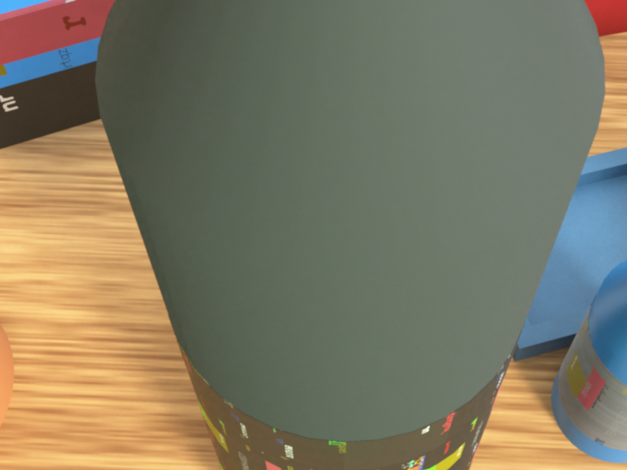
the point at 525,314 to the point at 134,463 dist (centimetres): 21.1
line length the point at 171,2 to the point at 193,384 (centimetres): 12.8
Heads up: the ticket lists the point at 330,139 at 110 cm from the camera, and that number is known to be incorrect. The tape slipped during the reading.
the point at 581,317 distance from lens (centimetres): 38.5
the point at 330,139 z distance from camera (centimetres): 13.7
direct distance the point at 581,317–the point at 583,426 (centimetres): 4.8
